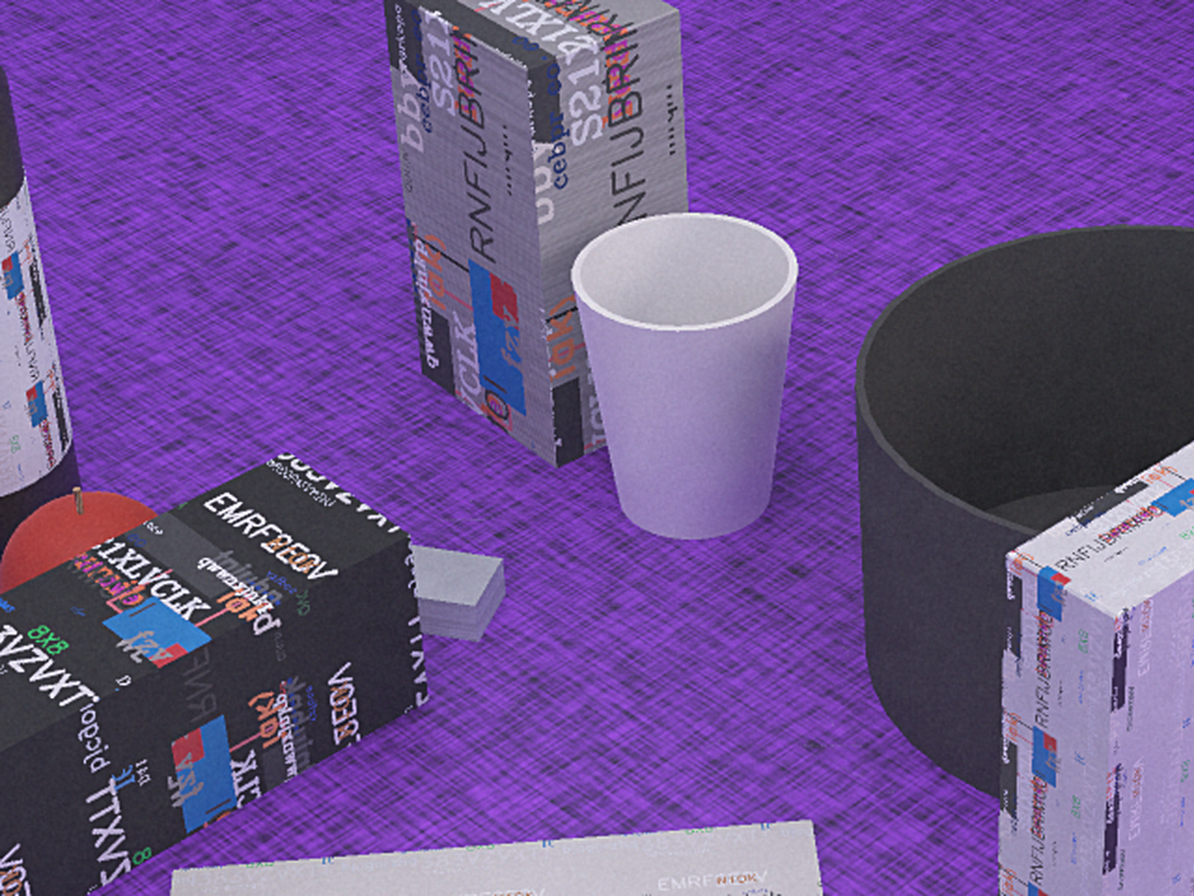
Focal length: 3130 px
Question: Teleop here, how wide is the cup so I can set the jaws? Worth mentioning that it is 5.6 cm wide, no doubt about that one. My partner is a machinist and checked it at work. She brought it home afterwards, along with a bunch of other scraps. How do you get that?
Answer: Real span = 5.6 cm, as given
There's nothing to calculate: the width is 5.6 cm.
